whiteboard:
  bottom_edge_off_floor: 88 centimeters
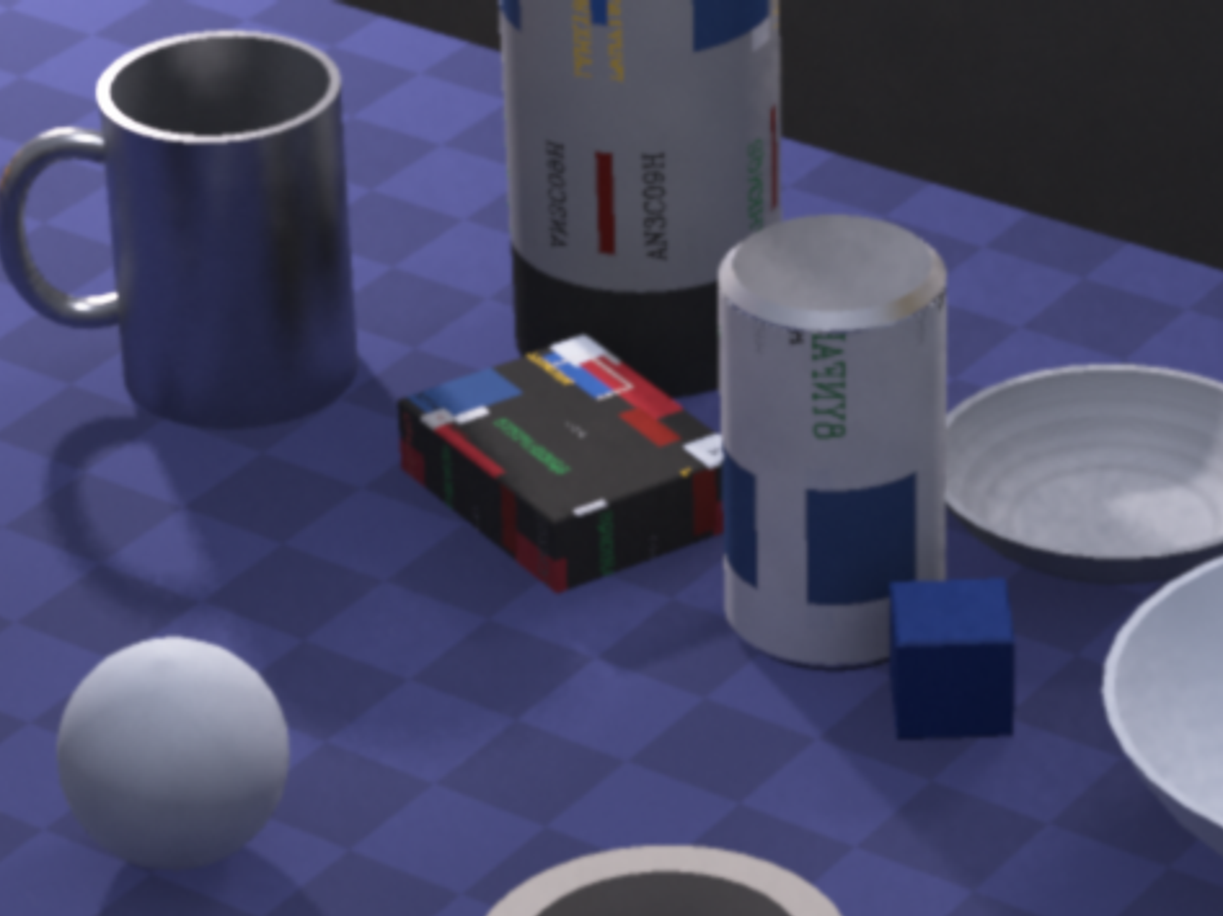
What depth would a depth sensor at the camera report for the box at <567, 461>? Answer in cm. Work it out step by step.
True span: about 8.3 cm
Endpoints: (448, 506), (700, 420)
Span in pixels = sqrt((700 - 448)^2 + (506 - 420)^2) = 266 px
Focal length: about 5520 px
Depth = focal length * true span / span in pixels = 5520 * 8.3 / 266 = 172.2 cm
